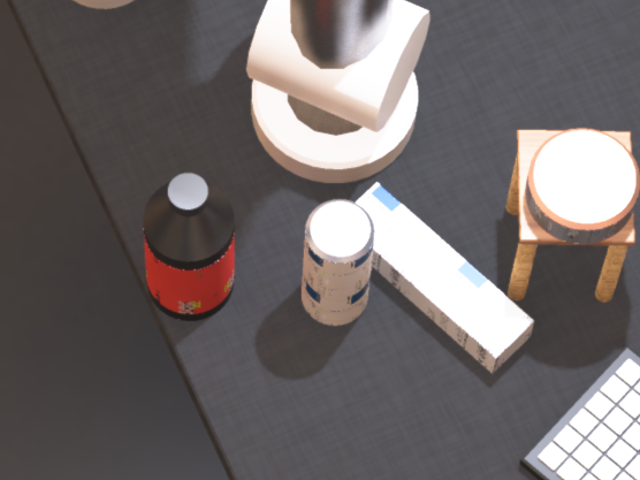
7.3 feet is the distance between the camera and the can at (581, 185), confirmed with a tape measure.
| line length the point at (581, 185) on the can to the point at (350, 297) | 0.7 feet |
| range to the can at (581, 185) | 7.3 feet |
